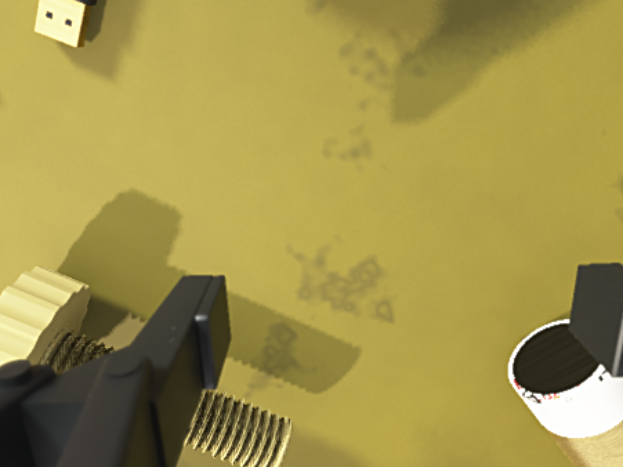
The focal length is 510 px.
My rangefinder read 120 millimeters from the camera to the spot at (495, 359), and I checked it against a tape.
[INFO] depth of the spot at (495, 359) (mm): 120
